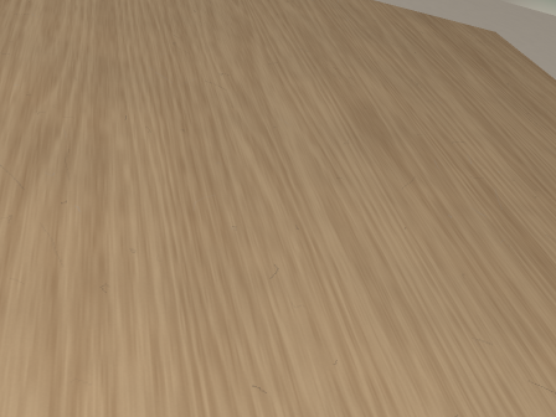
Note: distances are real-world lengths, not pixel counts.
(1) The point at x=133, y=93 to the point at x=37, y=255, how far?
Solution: 147 millimeters
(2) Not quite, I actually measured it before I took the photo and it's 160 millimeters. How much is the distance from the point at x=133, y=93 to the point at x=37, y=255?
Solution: 160 millimeters
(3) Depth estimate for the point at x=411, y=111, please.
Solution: 495 millimeters
